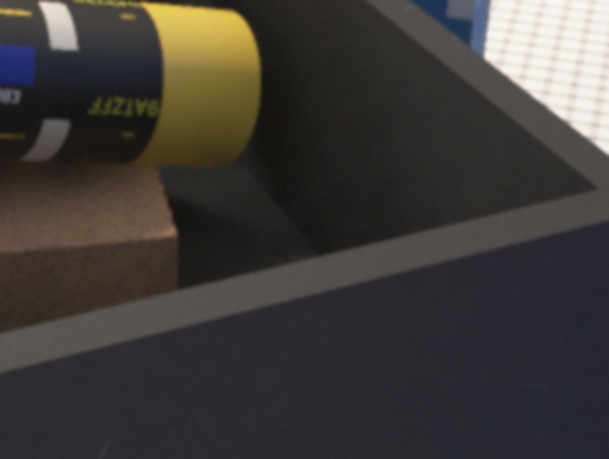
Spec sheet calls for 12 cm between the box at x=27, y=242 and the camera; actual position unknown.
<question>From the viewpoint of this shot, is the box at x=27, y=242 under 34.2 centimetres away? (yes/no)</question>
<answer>No</answer>
